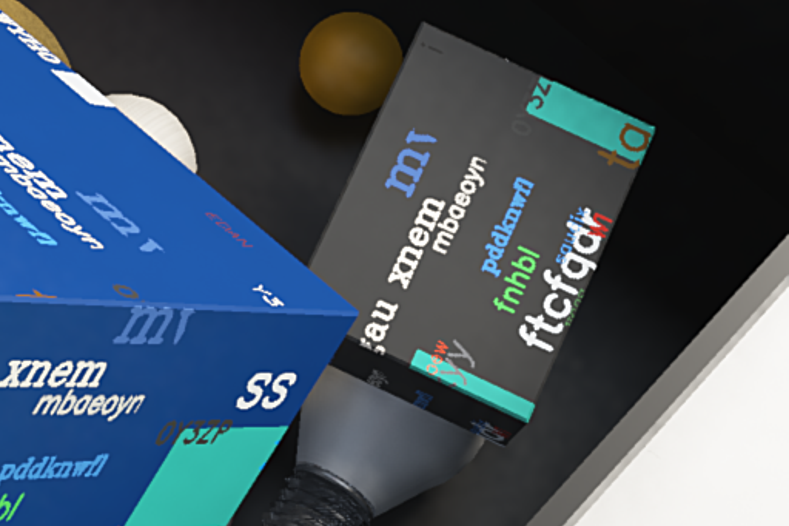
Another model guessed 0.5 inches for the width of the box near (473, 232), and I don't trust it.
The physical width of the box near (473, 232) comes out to 2.6 inches.
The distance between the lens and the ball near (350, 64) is 29.6 inches.
